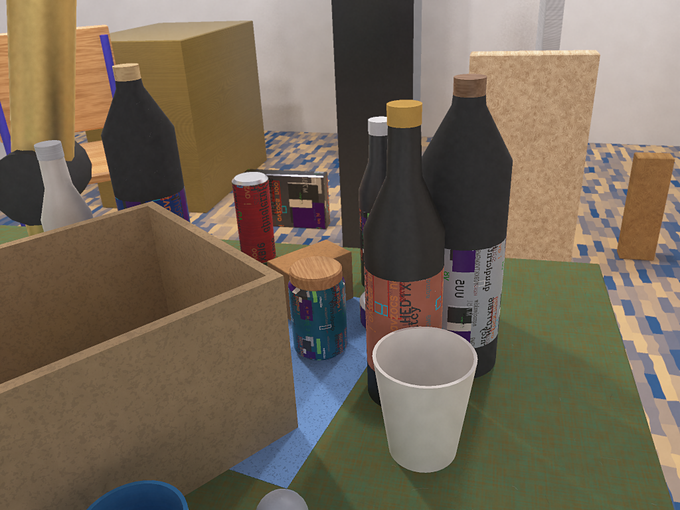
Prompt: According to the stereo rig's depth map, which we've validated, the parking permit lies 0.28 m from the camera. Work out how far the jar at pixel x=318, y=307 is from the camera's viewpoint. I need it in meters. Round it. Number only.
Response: 0.65

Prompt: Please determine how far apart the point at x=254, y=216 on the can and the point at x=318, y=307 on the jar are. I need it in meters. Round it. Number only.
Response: 0.27

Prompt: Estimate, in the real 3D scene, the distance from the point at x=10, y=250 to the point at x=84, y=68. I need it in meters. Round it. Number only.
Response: 1.69

